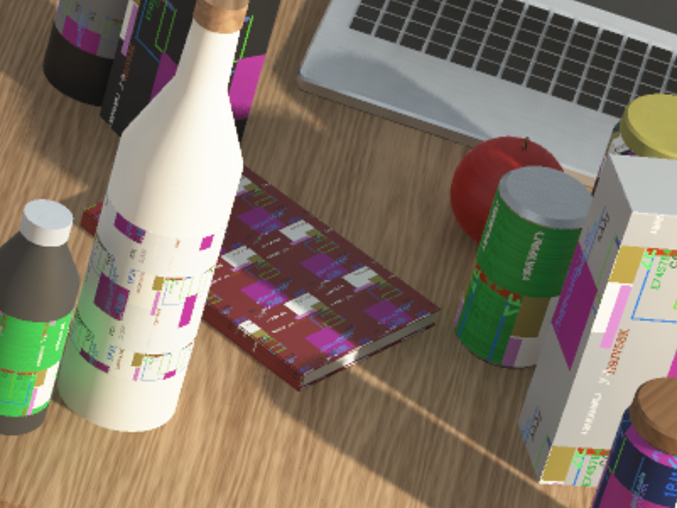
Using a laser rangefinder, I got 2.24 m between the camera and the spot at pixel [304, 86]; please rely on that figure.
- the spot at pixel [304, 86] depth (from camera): 2.24 m
